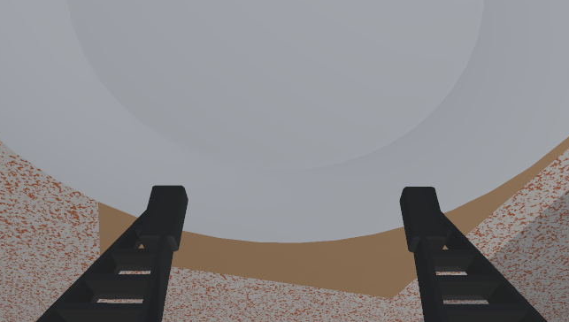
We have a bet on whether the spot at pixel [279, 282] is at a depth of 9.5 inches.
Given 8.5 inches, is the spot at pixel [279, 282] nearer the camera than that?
No
